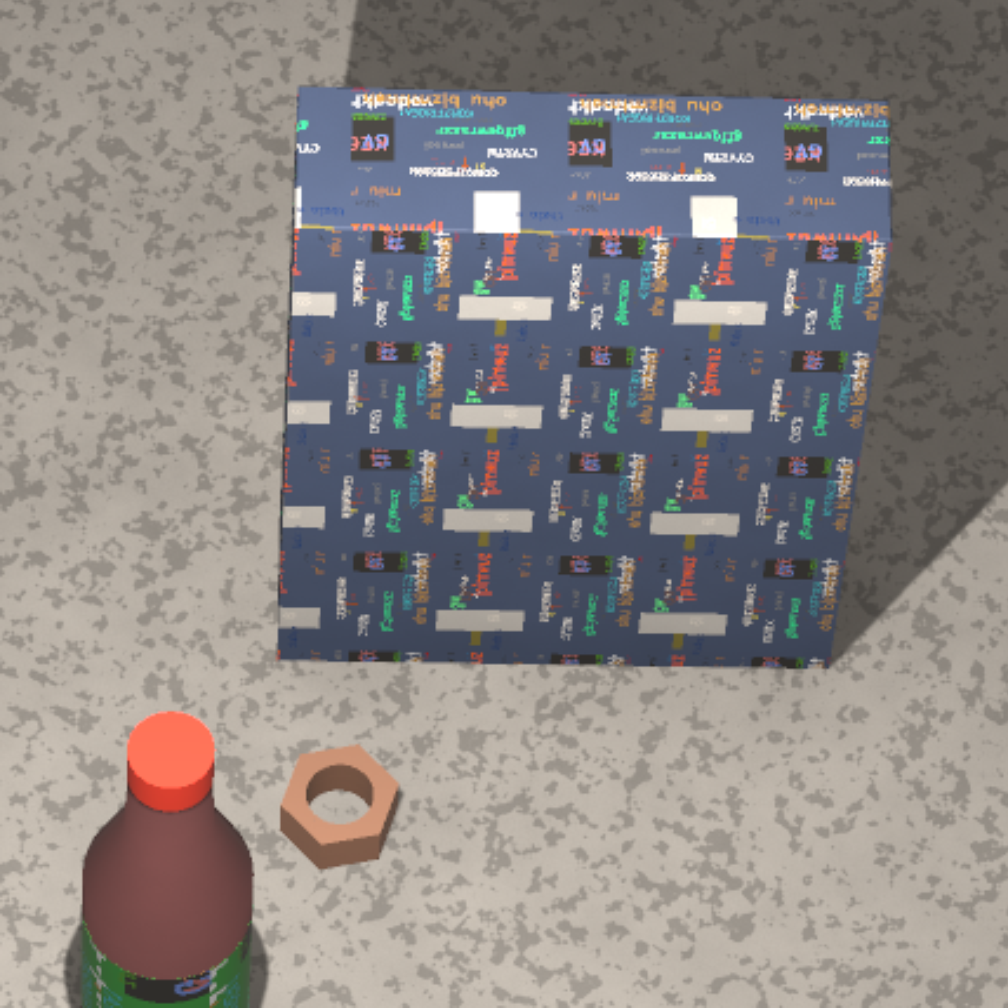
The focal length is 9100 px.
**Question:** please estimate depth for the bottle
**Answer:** around 318 cm

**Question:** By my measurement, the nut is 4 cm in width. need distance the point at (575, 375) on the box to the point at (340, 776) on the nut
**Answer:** around 21 cm

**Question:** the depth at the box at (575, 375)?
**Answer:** around 307 cm

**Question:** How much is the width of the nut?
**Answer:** 4 cm

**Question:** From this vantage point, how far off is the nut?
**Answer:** around 320 cm

